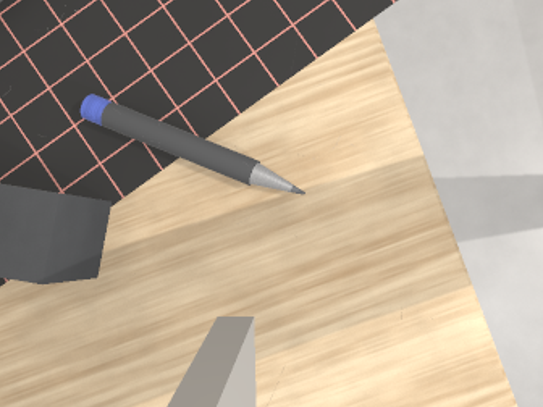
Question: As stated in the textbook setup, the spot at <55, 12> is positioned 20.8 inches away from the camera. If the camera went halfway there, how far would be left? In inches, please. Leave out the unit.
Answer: 10.4

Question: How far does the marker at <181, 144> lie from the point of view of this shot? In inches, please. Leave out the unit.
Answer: 19

